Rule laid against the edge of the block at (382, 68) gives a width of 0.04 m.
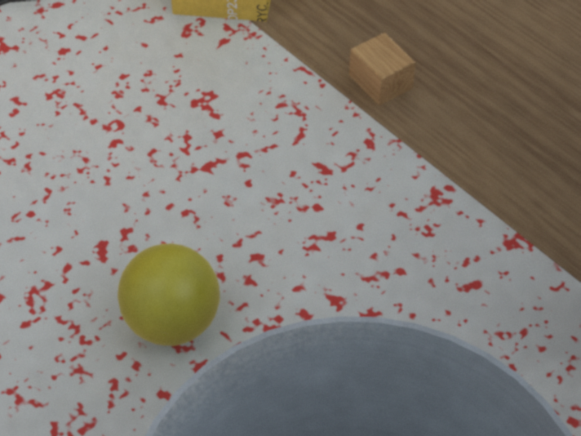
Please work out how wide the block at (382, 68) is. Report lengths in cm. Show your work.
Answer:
Real size = 4.0 cm (from the question)
No estimate is needed, so the answer is 4.0 cm.
